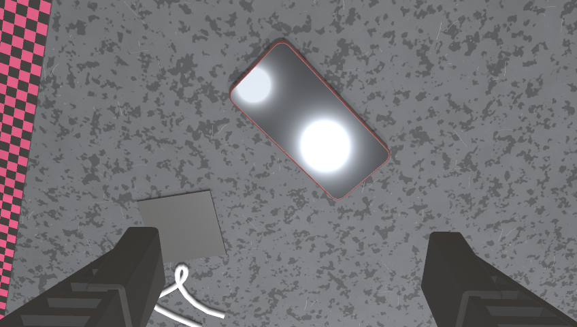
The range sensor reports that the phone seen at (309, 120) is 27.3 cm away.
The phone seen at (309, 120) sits 27.3 cm from the camera.
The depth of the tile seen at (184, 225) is 30.7 cm.
